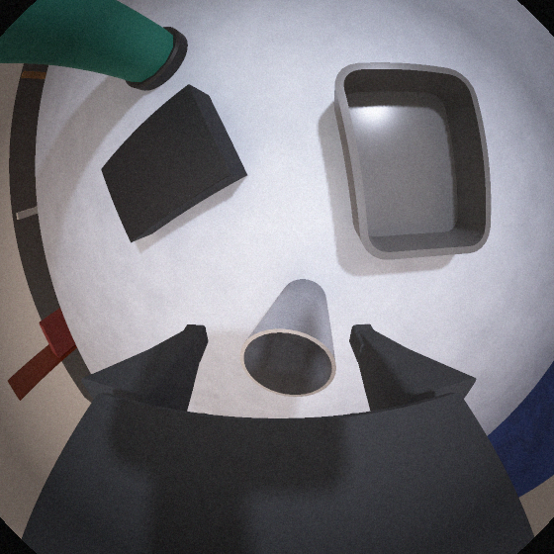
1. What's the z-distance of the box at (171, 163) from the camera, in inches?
6.9 inches
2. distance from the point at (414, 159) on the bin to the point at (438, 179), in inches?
1.2 inches
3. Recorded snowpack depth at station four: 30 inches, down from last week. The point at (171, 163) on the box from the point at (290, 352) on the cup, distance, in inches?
8.3 inches
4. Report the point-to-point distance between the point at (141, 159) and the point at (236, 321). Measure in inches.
8.6 inches
